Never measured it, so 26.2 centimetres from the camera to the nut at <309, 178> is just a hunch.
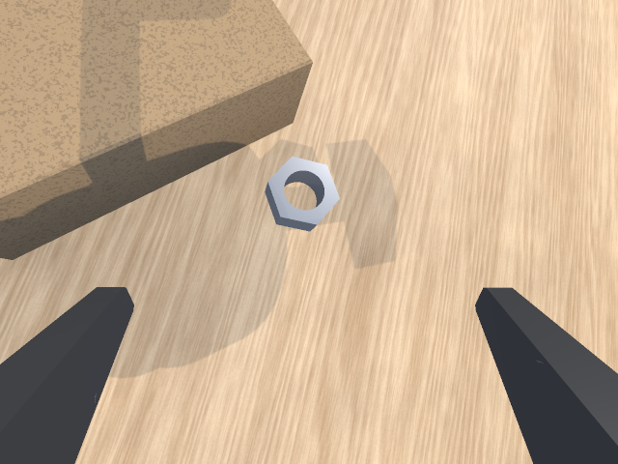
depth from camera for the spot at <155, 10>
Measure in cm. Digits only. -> 10.2
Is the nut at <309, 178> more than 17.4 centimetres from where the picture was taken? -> No.
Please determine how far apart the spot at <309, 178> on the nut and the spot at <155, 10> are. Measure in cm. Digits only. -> 7.6
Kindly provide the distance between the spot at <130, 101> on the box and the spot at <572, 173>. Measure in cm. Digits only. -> 21.4
